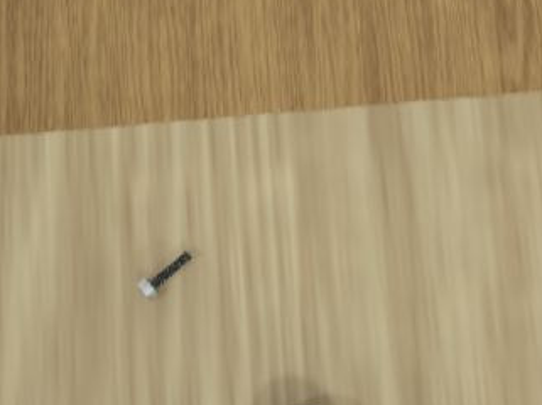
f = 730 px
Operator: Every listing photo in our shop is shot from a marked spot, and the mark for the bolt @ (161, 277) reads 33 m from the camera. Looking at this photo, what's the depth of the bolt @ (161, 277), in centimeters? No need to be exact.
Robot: Roughly 33 centimeters. The 33 m figure must have the wrong number or unit.
